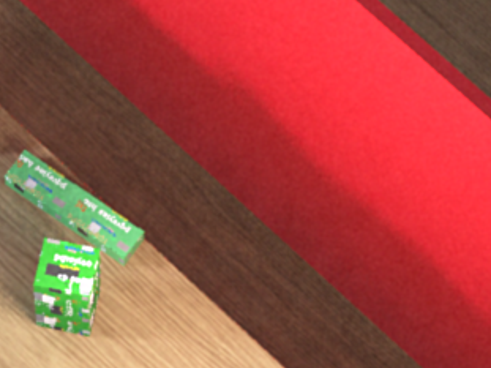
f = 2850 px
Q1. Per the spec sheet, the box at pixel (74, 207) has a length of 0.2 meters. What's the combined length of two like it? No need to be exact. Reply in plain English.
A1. That would be 0.4 meters.

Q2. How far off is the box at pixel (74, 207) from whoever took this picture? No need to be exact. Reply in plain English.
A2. That's 3.8 meters.

